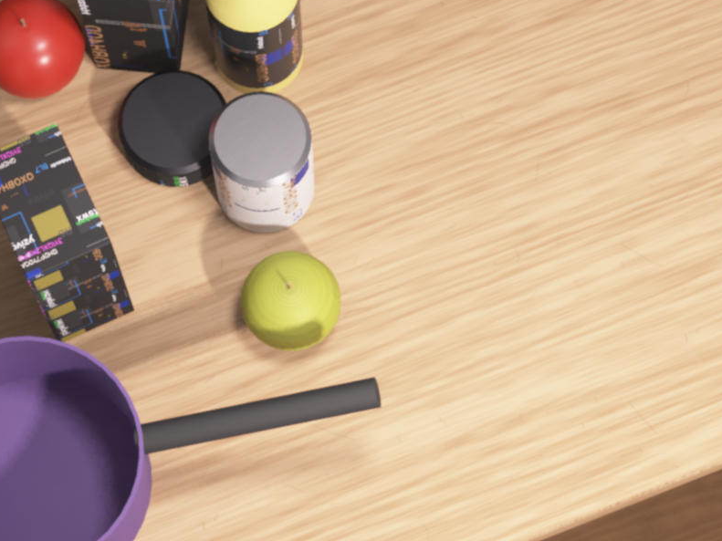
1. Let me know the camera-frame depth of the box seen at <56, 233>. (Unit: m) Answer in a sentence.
Its depth is about 1.5 m.
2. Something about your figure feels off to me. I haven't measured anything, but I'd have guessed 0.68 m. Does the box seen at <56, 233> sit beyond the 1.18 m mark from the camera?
yes
